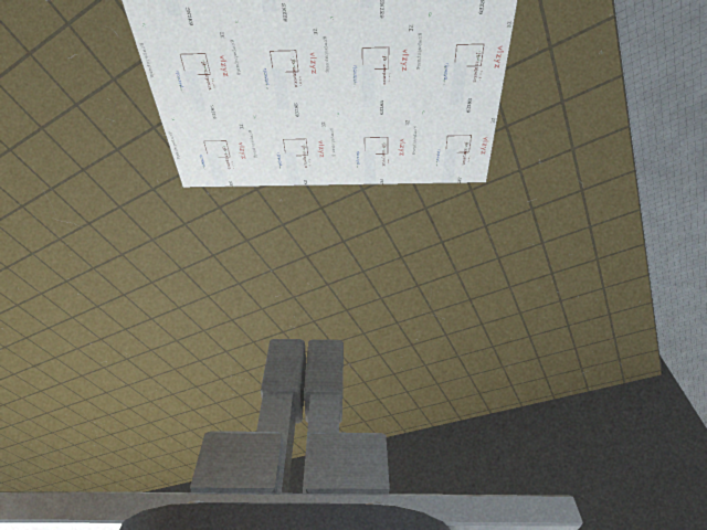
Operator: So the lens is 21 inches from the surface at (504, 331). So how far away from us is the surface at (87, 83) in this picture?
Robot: 14.2 inches
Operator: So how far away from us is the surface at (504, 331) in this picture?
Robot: 21 inches
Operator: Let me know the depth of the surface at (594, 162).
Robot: 15.3 inches
